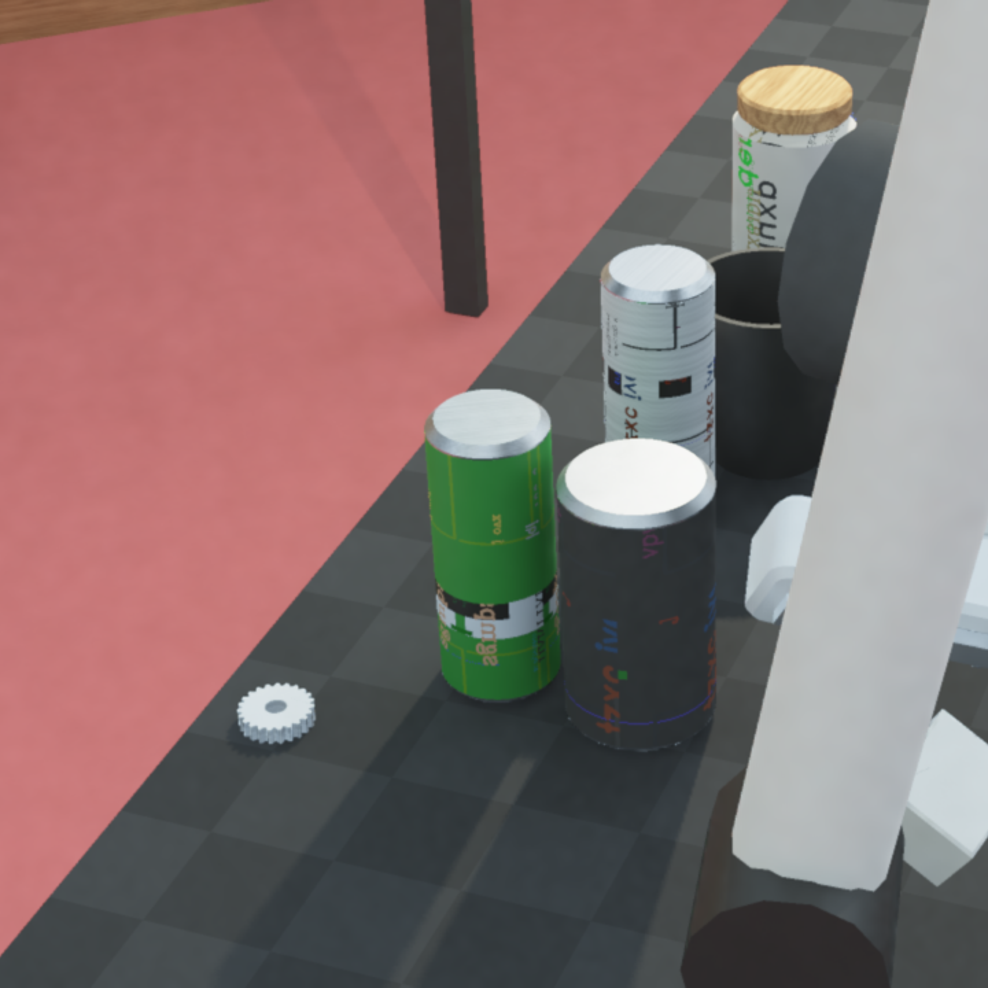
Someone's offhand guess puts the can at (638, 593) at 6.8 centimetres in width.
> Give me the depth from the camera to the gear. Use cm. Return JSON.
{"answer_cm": 111}
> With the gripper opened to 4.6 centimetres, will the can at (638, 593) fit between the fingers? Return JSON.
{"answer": false}
